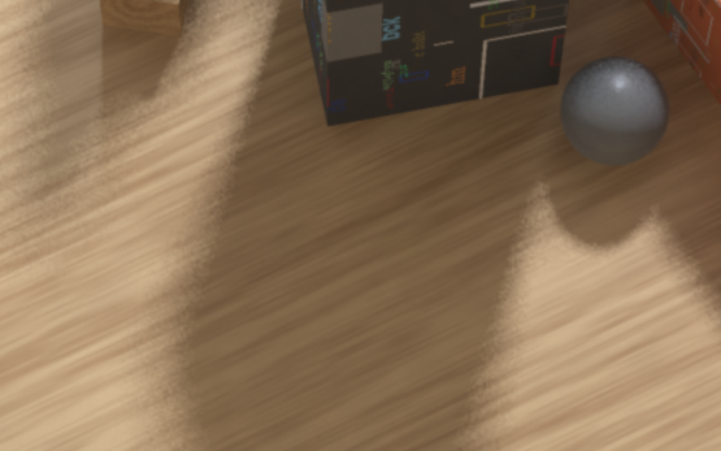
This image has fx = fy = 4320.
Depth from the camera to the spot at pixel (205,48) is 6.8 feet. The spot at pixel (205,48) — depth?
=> Based on your figure, 6.8 feet.
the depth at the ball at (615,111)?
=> 6.6 feet.
